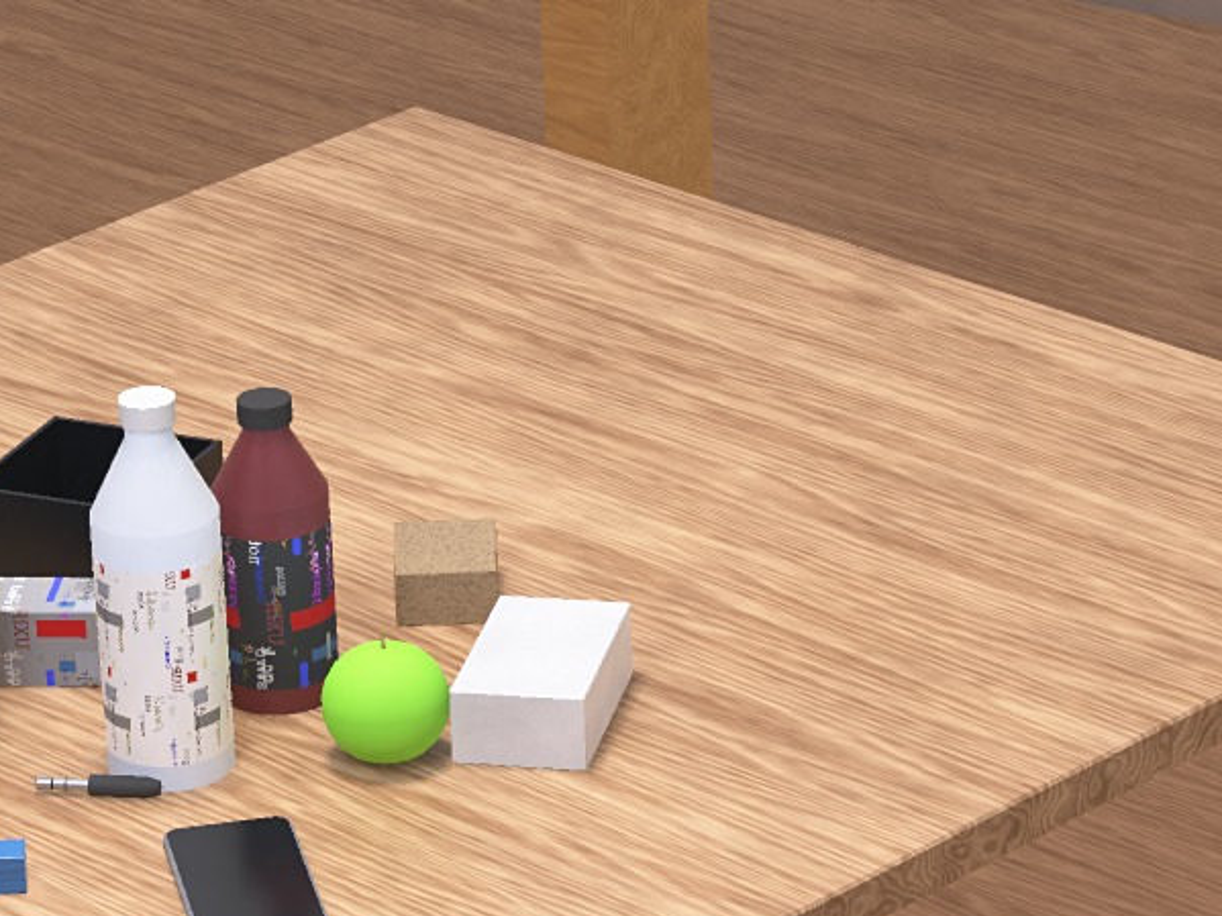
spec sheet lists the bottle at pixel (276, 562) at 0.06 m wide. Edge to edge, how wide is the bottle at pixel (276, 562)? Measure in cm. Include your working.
Physical size = 6.0 cm (as stated)
So the width is 6.0 cm.
